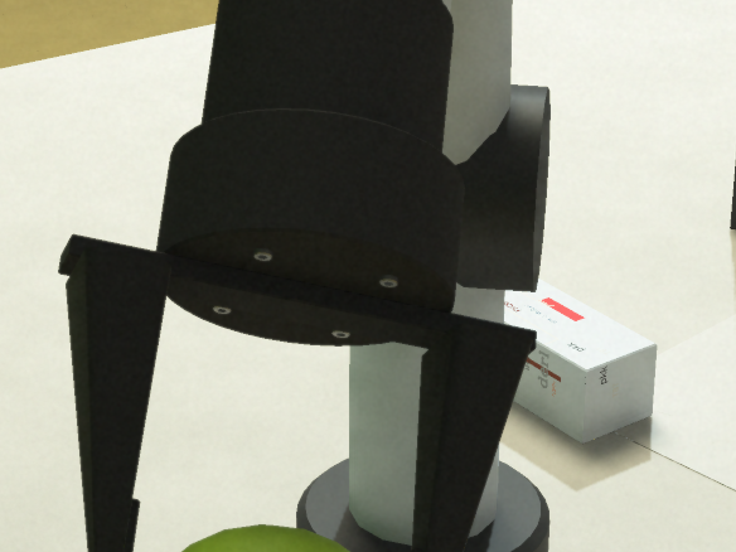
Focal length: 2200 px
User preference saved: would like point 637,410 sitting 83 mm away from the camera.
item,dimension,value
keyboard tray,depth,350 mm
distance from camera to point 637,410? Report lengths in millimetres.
around 1069 mm
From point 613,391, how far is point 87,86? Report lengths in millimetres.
around 542 mm
